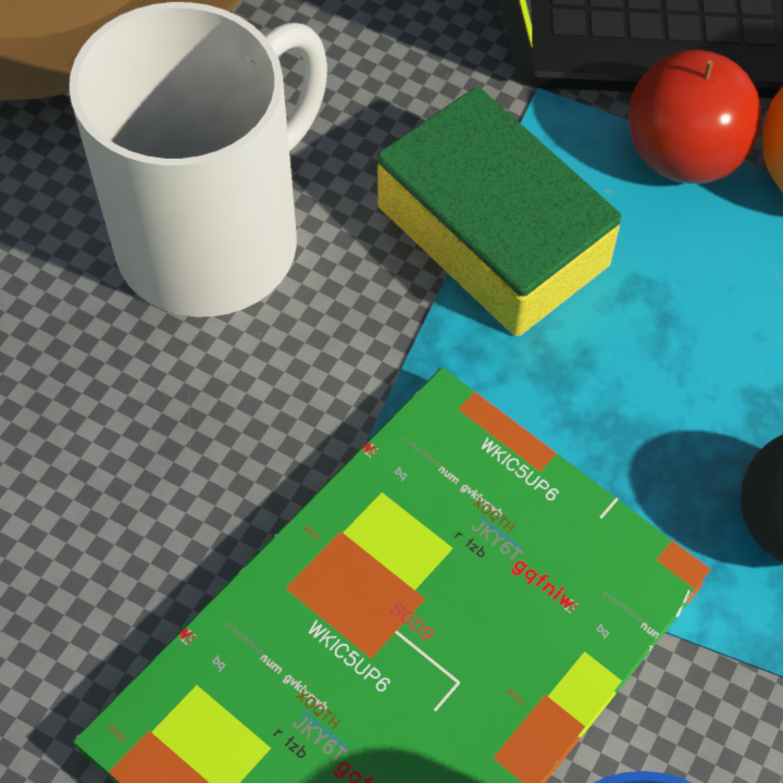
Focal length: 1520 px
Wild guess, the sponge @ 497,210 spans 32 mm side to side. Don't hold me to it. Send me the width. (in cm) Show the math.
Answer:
Depth ≈ 66.8 cm
Edges: (440, 264), (549, 150)
Size in the image = √((549 - 440)² + (264 - 150)²) = 158 px
Physical size = depth · size in the image / focal length = 66.8 · 158 / 1520 = 6.9 cm
